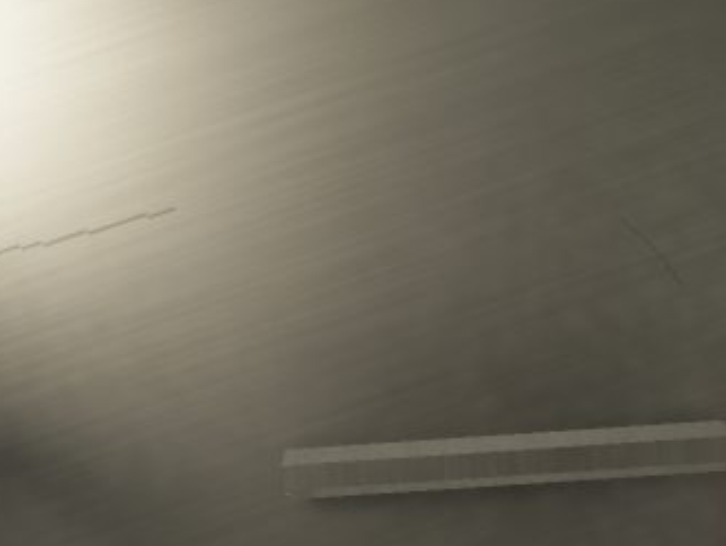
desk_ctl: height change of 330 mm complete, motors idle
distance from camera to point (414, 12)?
206 mm

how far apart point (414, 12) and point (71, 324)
91 mm

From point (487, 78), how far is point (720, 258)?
57 mm

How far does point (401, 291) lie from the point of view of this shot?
206 mm

